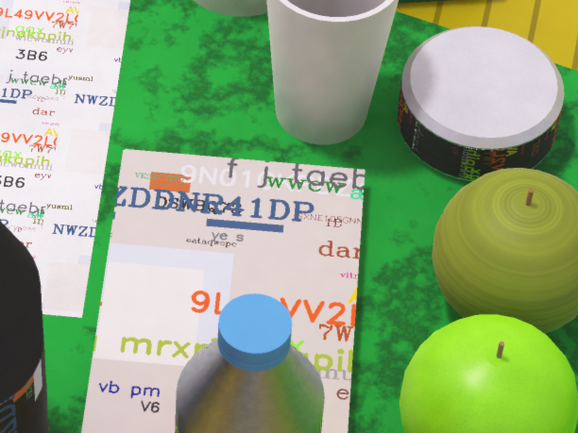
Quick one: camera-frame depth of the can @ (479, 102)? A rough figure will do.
Roughly 1.22 m.
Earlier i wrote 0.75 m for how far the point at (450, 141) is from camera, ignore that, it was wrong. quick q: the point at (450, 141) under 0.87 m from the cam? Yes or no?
No.
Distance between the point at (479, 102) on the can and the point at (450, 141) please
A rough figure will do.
Roughly 0.03 m.
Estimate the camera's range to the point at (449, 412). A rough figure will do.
Roughly 1.07 m.
